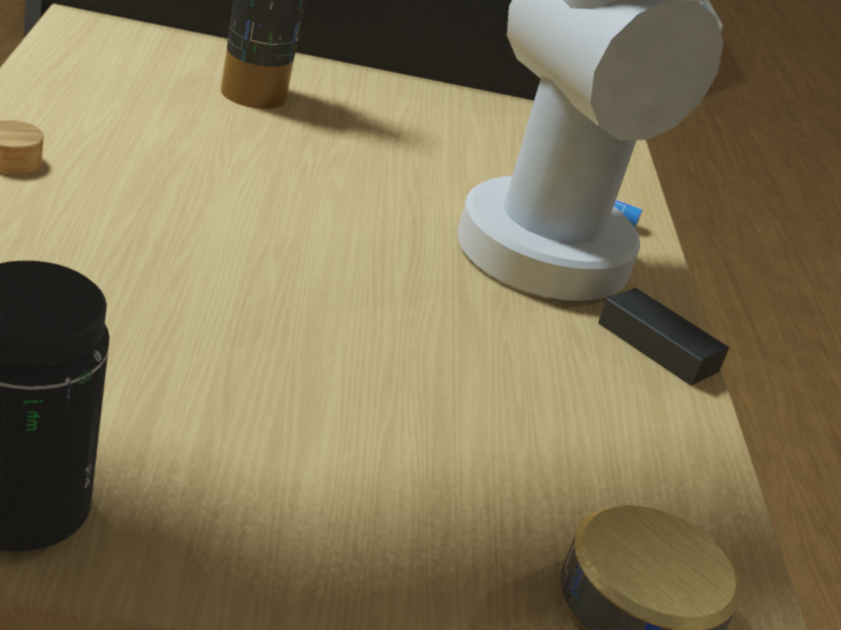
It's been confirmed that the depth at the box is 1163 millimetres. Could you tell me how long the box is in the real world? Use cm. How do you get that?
Depth: about 116.3 cm (as stated)
Edges: (606, 300), (718, 371)
Size in pixels = sqrt((718 - 606)^2 + (371 - 300)^2) = 133 px
Focal length: about 1250 px
Real size = depth * size in pixels / focal length = 116.3 * 133 / 1250 = 12.4 cm
